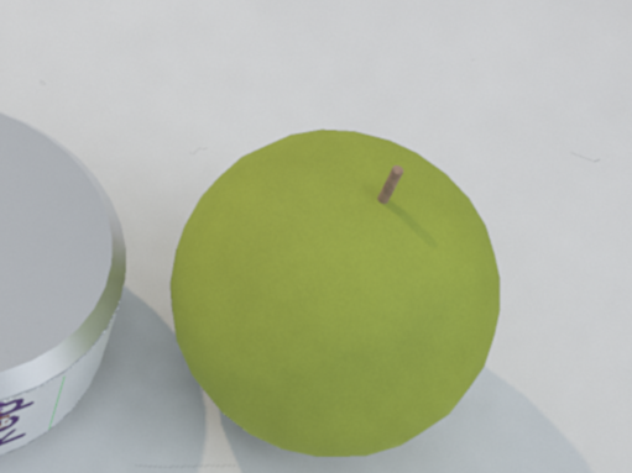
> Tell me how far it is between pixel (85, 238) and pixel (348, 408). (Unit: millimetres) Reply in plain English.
It's about 72 mm.
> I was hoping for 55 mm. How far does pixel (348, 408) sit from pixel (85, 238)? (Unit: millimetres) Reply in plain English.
Close to 72 mm.
